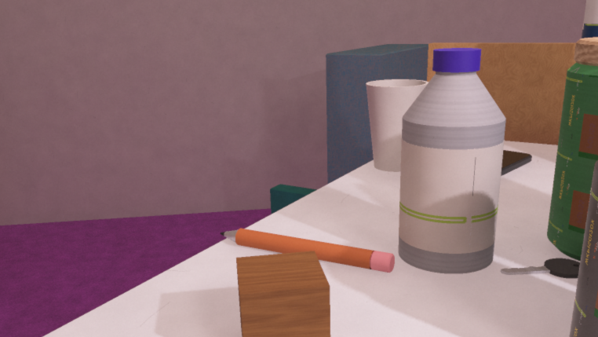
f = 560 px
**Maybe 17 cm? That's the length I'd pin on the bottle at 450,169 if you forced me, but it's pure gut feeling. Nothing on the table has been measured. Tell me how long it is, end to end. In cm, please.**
The longest visible dimension of the bottle at 450,169 is 14.7 cm.

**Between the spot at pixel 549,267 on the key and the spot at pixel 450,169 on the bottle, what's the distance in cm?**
A string stretched from the spot at pixel 549,267 on the key to the spot at pixel 450,169 on the bottle would measure 9.9 cm.

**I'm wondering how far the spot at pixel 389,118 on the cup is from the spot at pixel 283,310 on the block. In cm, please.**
As the crow flies, the spot at pixel 283,310 on the block to the spot at pixel 389,118 on the cup is 37.2 cm.

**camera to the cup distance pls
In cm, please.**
The cup has a depth from the camera of 60.2 cm.

